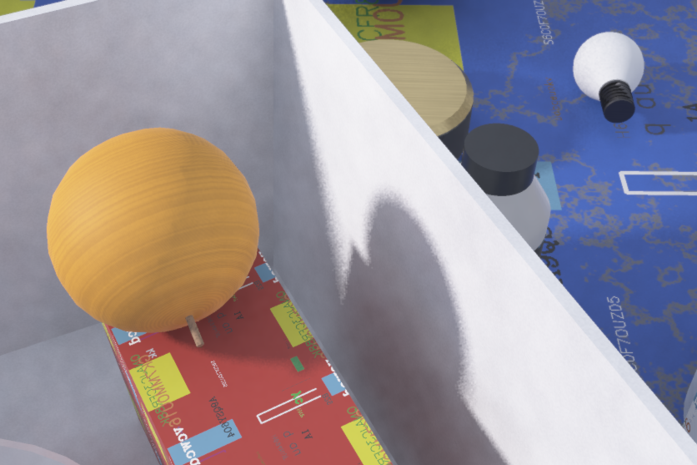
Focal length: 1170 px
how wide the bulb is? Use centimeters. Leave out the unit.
3.6
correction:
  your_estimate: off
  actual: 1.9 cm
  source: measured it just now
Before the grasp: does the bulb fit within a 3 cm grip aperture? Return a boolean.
true
